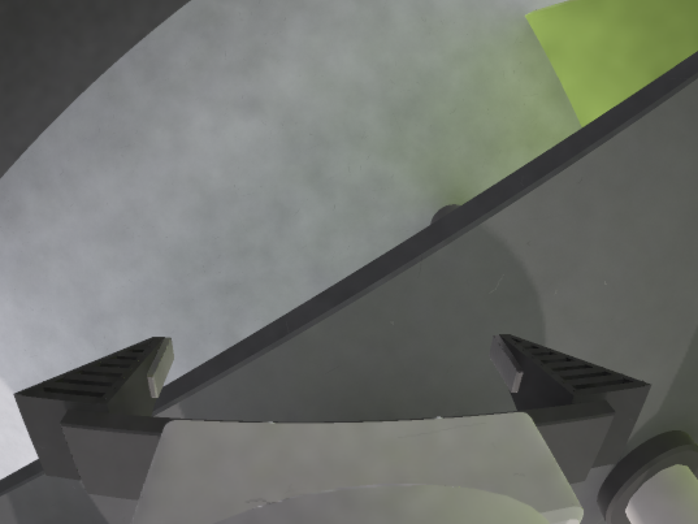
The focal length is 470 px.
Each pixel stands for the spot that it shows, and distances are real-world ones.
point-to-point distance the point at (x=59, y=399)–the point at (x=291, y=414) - 6.6 inches
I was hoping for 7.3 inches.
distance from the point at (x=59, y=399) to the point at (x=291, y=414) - 6.6 inches
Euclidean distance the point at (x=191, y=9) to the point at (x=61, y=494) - 29.9 inches
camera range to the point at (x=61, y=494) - 10.5 inches
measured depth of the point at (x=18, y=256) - 33.5 inches
